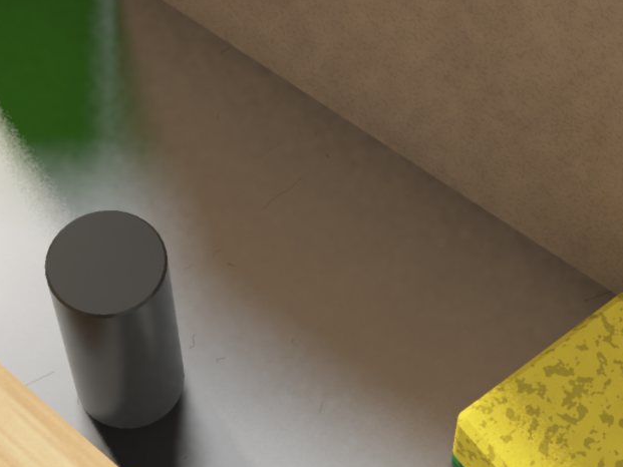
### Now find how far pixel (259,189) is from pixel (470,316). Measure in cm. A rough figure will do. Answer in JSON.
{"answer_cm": 7}

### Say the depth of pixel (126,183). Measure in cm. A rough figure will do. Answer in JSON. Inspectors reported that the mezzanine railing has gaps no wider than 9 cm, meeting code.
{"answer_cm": 54}

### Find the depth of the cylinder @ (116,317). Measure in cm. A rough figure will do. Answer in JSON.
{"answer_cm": 45}

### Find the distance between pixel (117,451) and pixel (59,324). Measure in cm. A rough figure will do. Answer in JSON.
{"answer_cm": 5}

